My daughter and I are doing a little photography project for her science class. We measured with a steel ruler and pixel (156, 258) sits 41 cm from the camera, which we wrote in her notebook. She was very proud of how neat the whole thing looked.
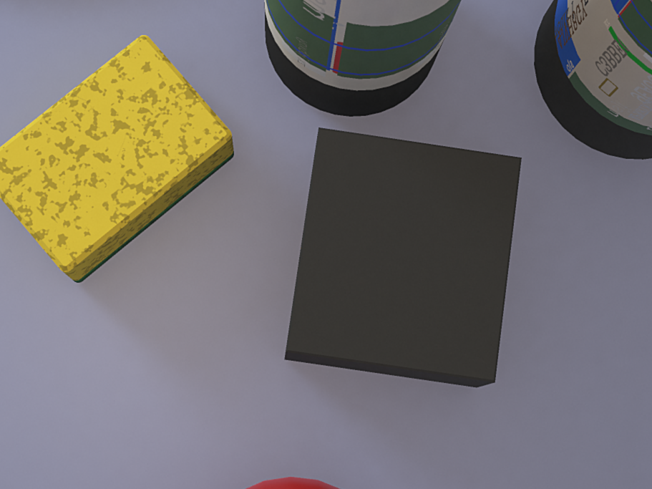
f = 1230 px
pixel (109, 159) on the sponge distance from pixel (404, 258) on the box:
9.7 cm
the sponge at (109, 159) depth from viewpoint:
38.6 cm
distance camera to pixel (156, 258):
41 cm
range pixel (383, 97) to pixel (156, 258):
9.2 cm
